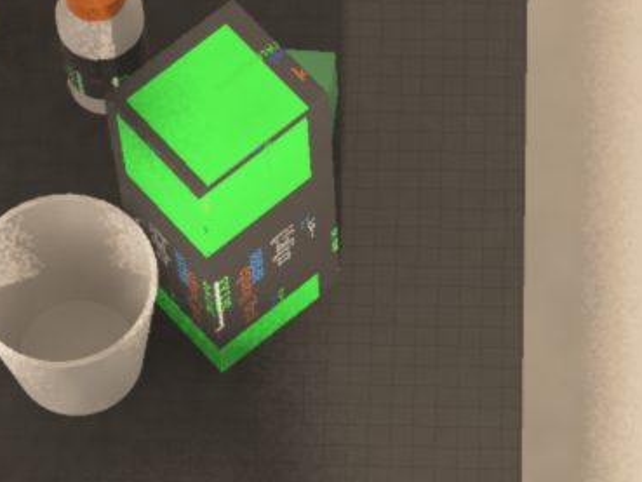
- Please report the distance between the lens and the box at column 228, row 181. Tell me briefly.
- Roughly 153 centimeters.
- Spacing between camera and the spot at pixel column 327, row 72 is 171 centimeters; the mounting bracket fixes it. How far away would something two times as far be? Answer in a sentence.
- That comes to 342 centimeters.
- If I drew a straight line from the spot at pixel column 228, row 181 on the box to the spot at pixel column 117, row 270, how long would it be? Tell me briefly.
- Straight line: 16 centimeters.
